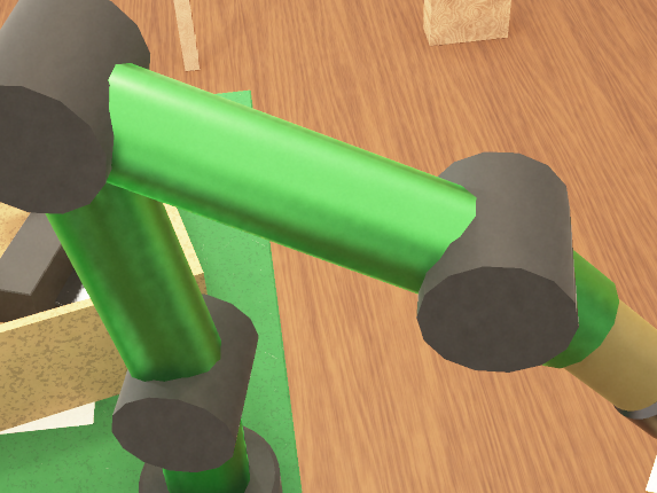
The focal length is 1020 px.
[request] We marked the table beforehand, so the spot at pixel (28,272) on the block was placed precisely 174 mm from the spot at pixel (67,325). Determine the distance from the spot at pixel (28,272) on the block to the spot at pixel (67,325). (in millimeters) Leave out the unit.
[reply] 174
